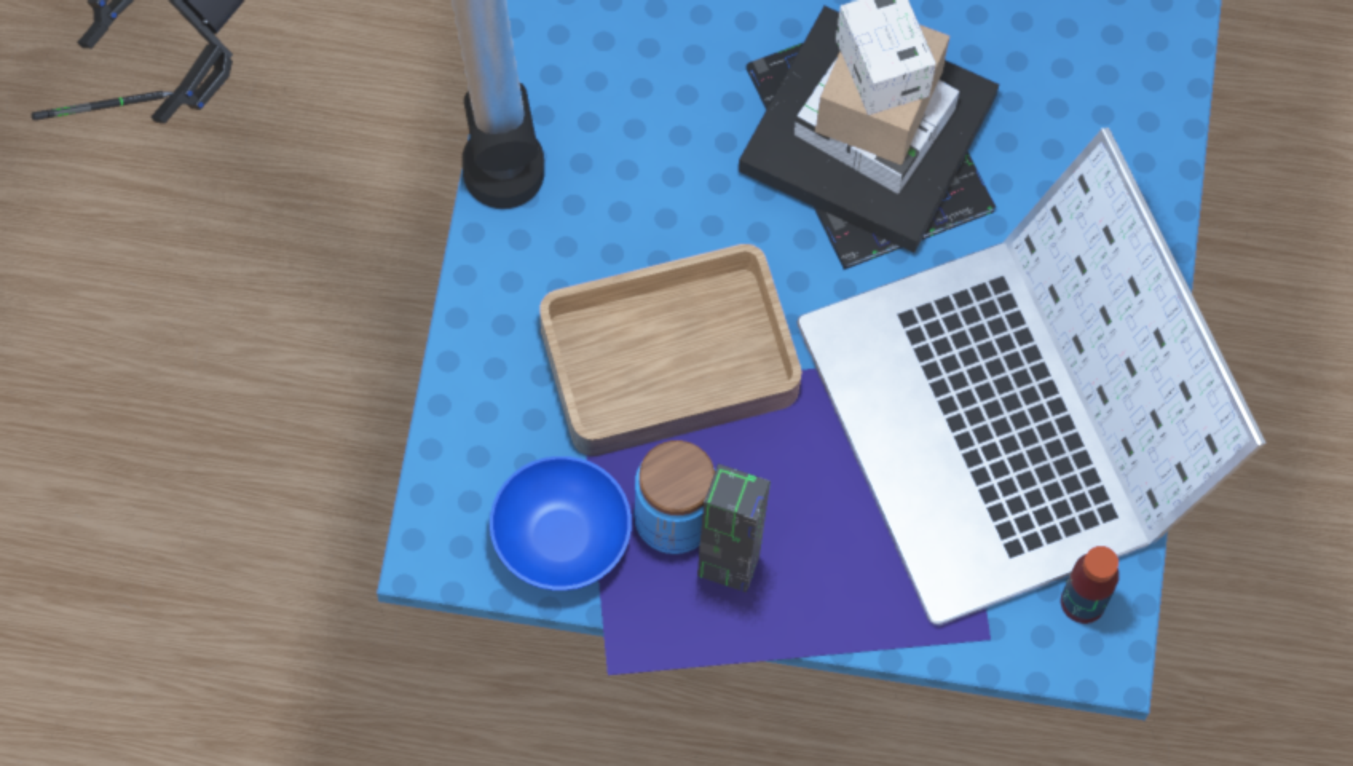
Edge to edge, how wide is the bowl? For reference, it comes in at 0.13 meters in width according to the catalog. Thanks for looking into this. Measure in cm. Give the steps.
True size ≈ 13.0 cm (from the question)
There's nothing to calculate: the width is 13.0 cm.
